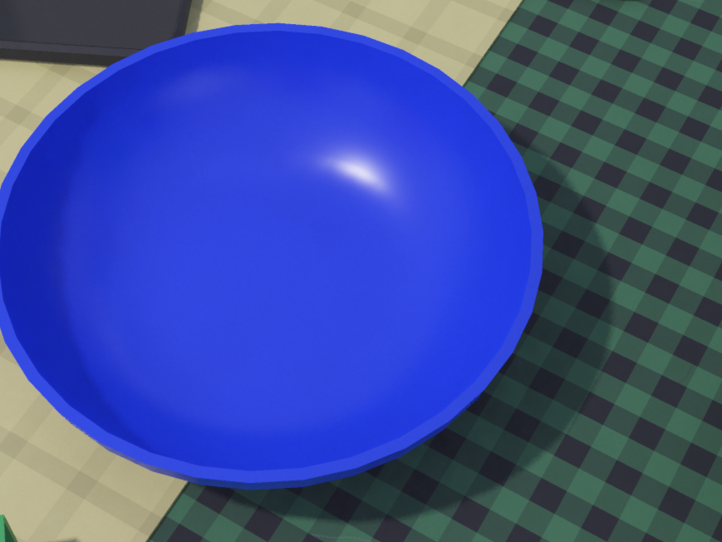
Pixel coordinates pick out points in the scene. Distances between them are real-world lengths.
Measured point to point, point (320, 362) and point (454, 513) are 2.1 in apart.
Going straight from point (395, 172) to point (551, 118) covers 2.3 in.
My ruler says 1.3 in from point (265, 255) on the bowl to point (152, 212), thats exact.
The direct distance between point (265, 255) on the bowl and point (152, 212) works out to 1.3 in.
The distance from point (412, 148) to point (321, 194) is 1.1 in.
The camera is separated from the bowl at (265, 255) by 14.2 in.
